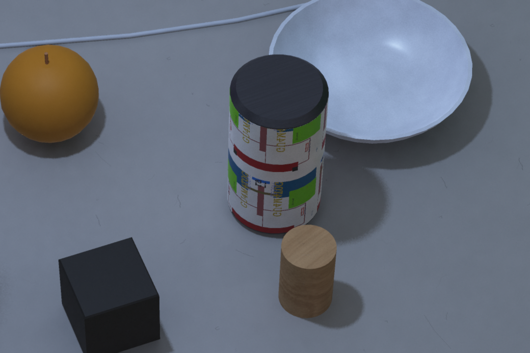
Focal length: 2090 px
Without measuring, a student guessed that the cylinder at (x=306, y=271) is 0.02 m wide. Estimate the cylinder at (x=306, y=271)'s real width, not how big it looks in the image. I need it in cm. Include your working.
Distance ~ 139.4 cm
Edge pixels: (280, 269), (334, 273)
Span in the image = sqrt((334 - 280)**2 + (273 - 269)**2) = 54 px
True span = distance * span in the image / focal length = 139.4 * 54 / 2090 = 3.6 cm
